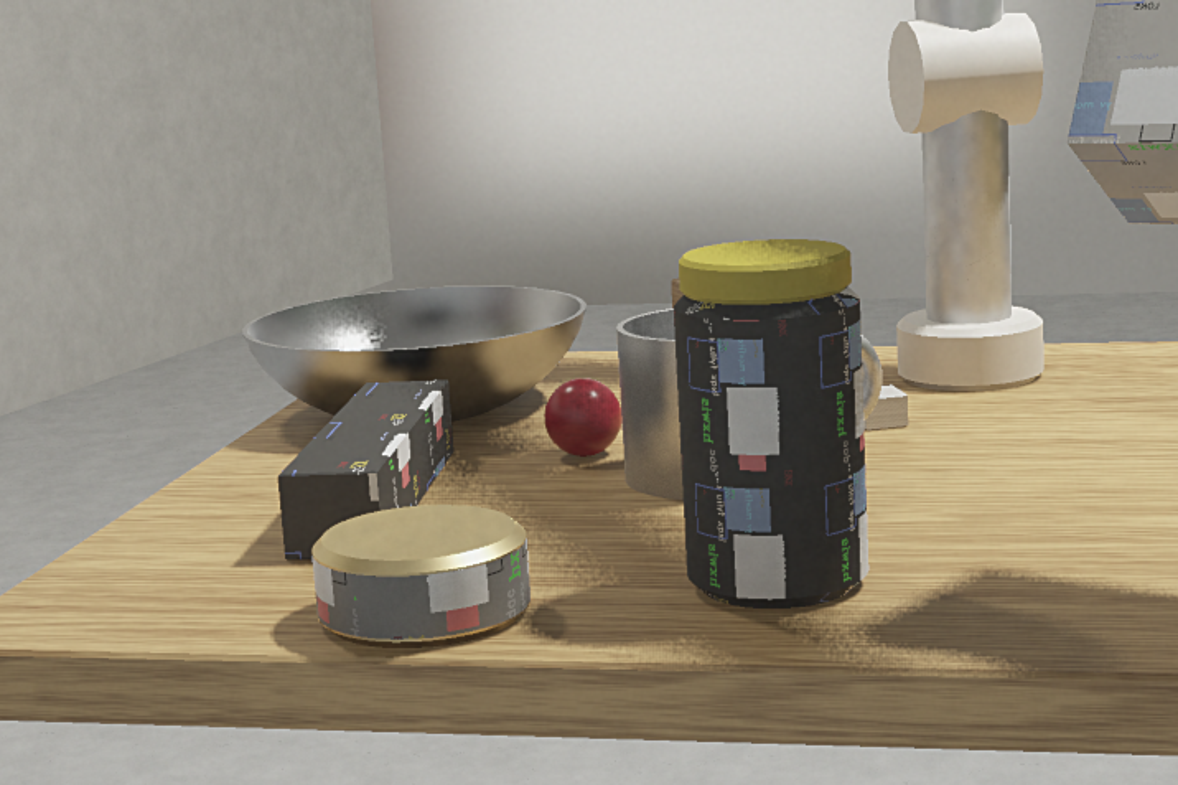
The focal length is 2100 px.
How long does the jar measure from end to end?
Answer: 5.7 inches.
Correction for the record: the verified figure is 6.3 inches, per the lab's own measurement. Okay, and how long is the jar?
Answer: 6.3 inches.
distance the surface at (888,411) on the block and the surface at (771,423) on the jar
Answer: 13.3 inches.
